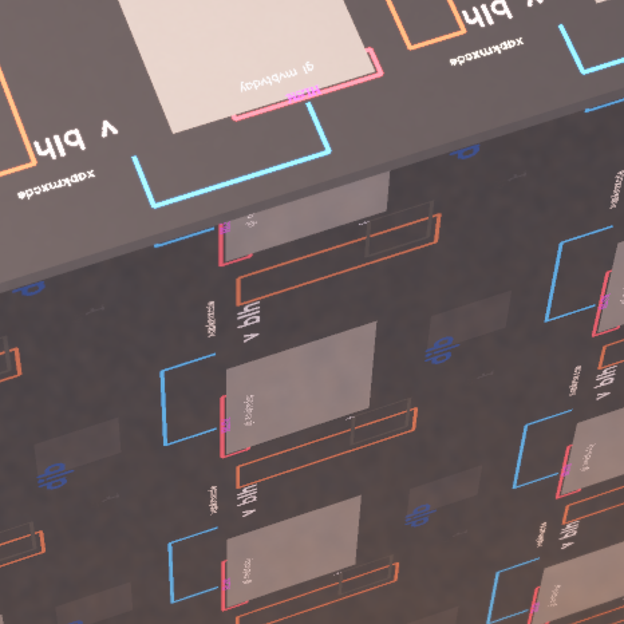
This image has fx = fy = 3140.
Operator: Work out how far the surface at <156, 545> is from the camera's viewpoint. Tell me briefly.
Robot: 17.1 inches, roughly.
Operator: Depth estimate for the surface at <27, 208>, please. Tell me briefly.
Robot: About 14.2 inches.
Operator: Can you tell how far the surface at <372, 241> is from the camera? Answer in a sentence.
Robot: The surface at <372, 241> sits about 14.9 inches away.
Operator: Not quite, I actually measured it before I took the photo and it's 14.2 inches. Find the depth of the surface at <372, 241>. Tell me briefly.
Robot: 14.2 inches, as you mentioned.
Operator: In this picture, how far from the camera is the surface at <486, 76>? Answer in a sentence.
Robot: The camera is 13.9 inches from the surface at <486, 76>.
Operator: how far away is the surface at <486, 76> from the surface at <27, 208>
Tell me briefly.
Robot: 2.1 inches
